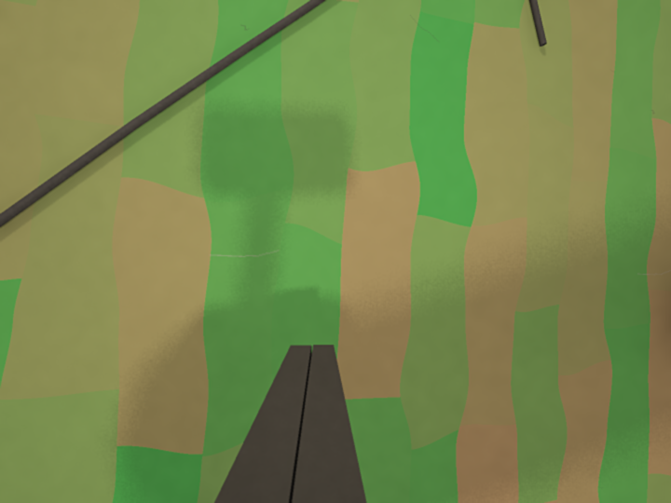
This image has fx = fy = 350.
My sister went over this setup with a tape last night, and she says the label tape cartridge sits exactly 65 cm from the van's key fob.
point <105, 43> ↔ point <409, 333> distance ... 21.4 cm
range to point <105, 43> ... 16.6 cm
